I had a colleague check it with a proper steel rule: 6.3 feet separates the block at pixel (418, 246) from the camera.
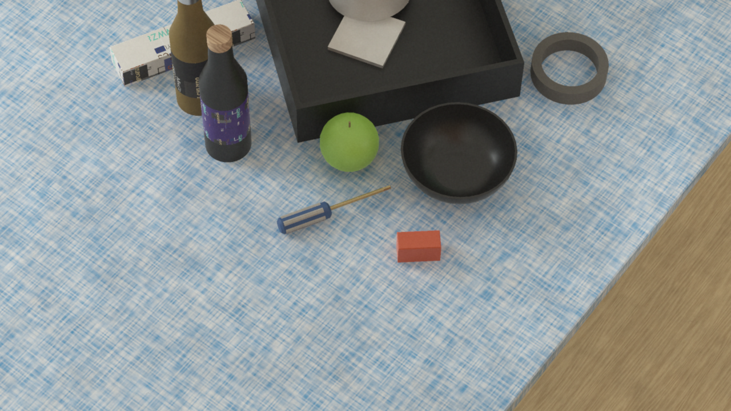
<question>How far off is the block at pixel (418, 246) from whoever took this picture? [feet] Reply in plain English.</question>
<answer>Seen from the camera, the block at pixel (418, 246) lies at a depth of 6.3 feet.</answer>
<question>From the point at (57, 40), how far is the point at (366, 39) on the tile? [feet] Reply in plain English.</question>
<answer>A string stretched from the point at (366, 39) on the tile to the point at (57, 40) would measure 1.1 feet.</answer>
